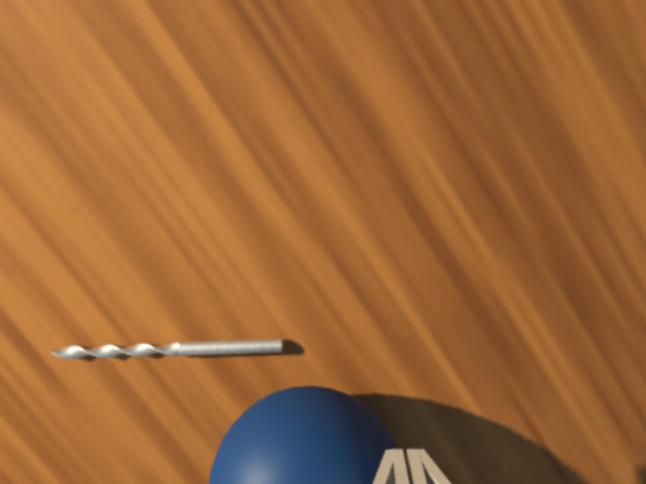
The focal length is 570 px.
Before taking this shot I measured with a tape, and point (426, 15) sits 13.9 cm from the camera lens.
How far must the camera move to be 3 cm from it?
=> 10.9 cm.
